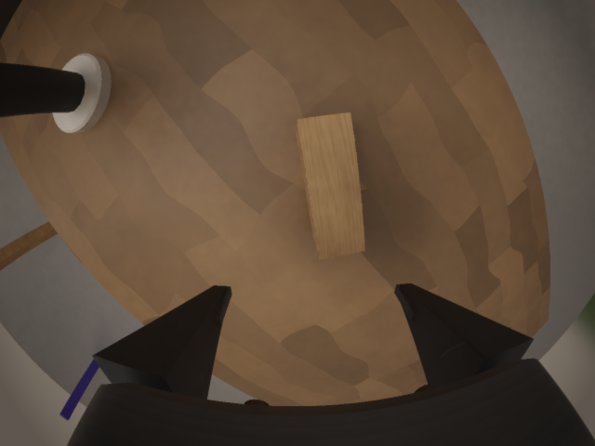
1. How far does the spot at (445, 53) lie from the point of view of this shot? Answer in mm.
181 mm
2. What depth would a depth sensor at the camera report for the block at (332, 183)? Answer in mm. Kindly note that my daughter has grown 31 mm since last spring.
171 mm
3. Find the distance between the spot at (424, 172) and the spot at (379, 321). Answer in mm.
193 mm
